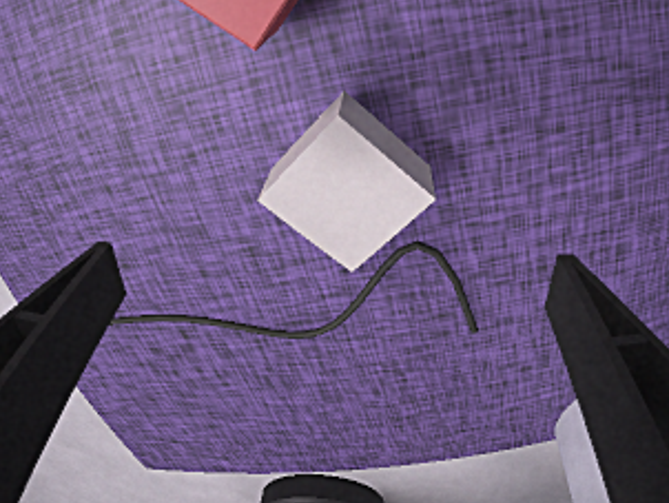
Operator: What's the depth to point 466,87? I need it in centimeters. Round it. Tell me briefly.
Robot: 17cm.
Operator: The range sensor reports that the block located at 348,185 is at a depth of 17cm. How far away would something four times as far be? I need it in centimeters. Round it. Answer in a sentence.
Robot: Going by the figure you gave, it's 68cm.
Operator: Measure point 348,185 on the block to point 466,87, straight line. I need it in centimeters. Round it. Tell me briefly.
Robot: Straight line: 6cm.
